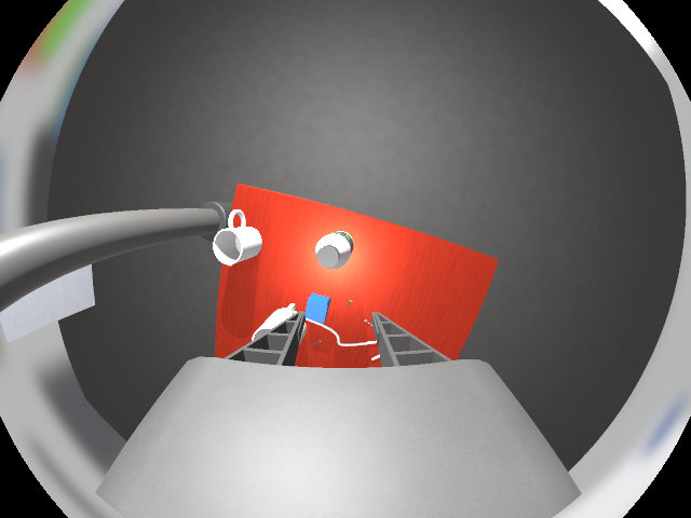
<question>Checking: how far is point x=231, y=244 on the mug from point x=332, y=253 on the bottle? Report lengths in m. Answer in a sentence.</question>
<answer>That's roughly 0.275 meters.</answer>
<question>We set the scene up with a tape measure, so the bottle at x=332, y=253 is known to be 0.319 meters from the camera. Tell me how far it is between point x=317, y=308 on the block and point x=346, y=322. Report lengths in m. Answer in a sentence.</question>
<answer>It comes to 0.081 meters.</answer>
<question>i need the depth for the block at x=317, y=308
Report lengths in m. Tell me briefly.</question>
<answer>0.455 meters from the camera.</answer>
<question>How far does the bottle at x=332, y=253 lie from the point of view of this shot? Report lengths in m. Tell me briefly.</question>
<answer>0.319 meters, going by the figure you gave.</answer>
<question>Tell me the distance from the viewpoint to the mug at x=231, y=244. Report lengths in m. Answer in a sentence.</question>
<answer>The depth is 0.47 meters.</answer>
